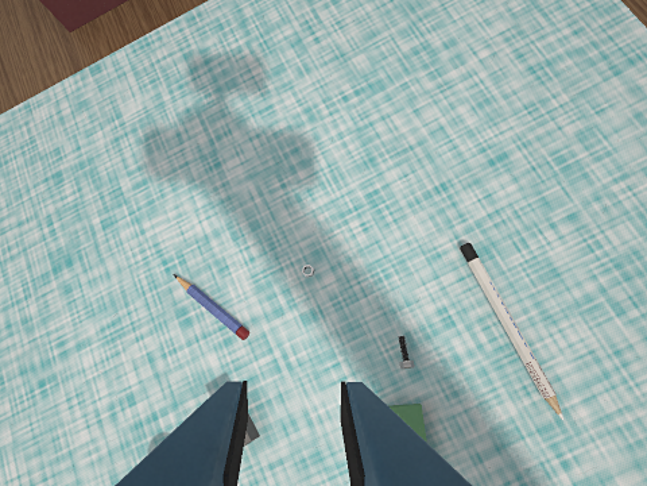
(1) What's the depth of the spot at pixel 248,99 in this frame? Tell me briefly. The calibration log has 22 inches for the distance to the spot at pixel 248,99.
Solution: 22 inches from the camera.
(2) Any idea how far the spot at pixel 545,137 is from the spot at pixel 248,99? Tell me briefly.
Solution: I get 13 inches.
